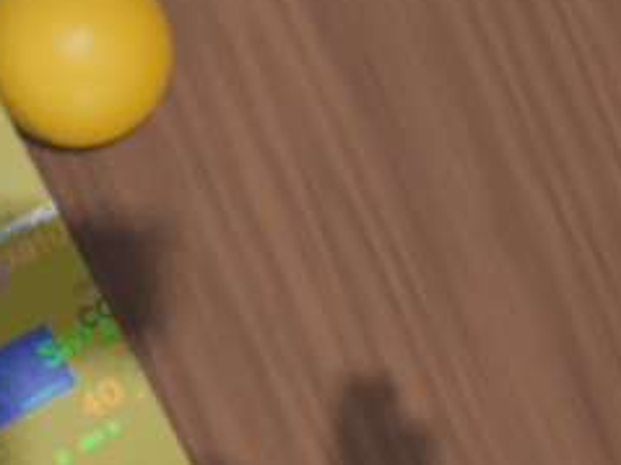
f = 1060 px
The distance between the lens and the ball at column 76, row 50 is 211 mm.
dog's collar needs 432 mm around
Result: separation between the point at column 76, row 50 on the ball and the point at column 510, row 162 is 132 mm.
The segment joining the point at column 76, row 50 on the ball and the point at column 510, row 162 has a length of 132 mm.
